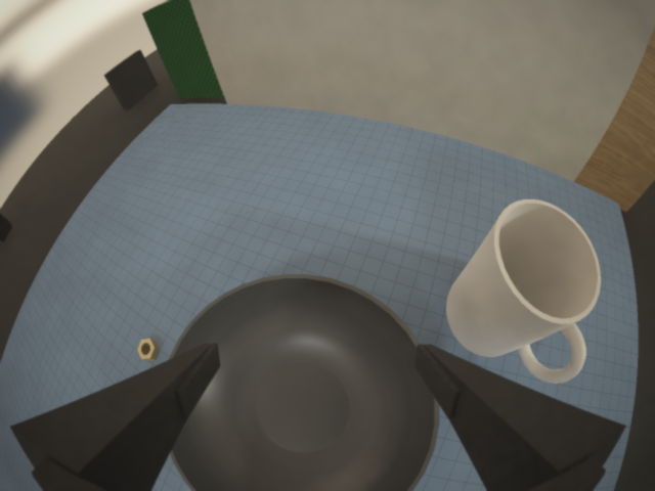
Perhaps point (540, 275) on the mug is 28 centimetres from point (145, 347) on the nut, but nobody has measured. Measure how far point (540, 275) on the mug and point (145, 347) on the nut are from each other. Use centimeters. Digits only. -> 35.9
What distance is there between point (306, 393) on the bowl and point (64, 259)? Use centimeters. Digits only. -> 40.9
